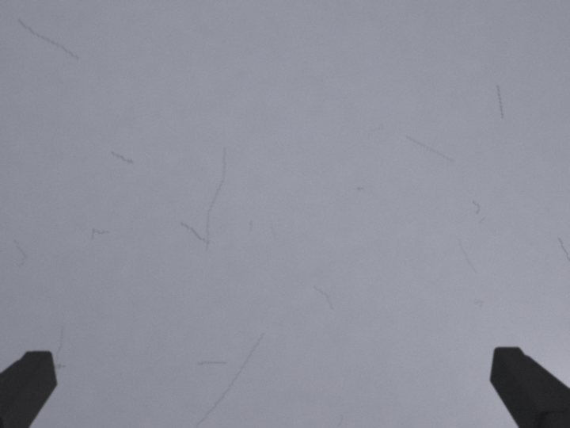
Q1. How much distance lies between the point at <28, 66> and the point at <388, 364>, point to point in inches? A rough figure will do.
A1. 5 in

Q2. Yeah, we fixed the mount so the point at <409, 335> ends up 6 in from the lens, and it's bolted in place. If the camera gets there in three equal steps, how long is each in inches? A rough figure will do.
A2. 2 in

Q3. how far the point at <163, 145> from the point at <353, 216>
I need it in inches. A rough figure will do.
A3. 2 in

